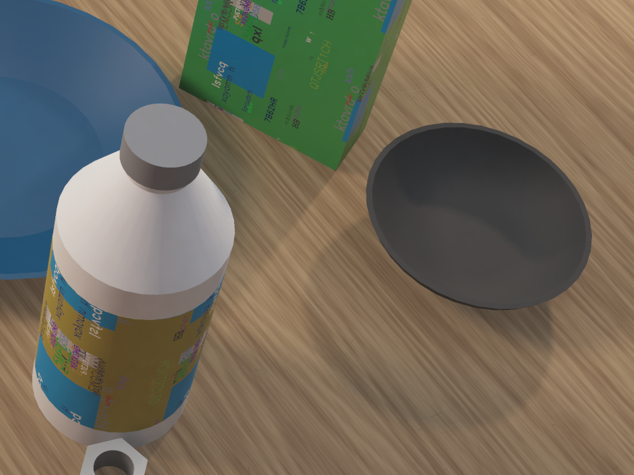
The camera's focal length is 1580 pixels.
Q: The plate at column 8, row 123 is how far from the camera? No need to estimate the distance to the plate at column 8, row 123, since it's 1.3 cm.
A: 1.3 cm can't be right. It looks like about 76.3 cm.
